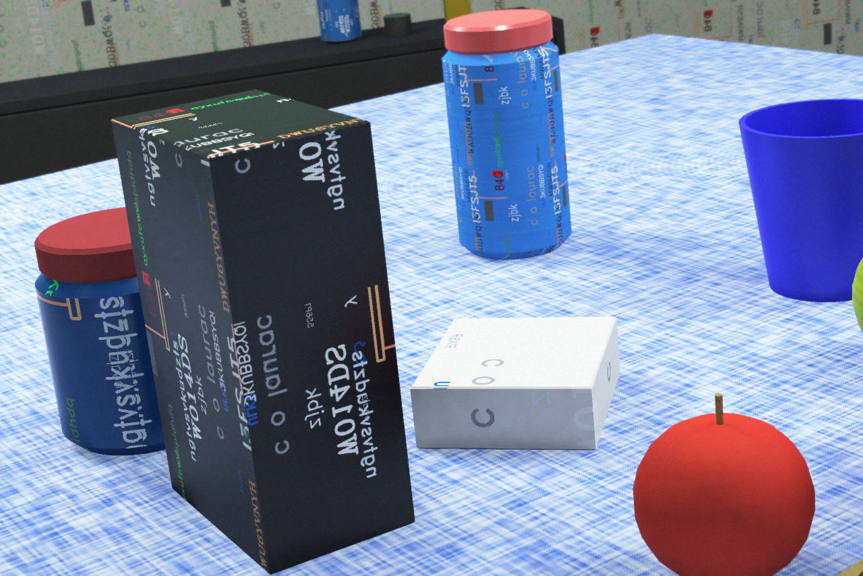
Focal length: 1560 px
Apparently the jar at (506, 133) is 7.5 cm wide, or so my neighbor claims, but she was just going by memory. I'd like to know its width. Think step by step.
Depth: about 87.1 cm
Edges: (450, 139), (563, 130)
Size in pixels = sqrt((563 - 450)^2 + (139 - 130)^2) = 113 px
True size = depth * size in pixels / focal length = 87.1 * 113 / 1560 = 6.3 cm
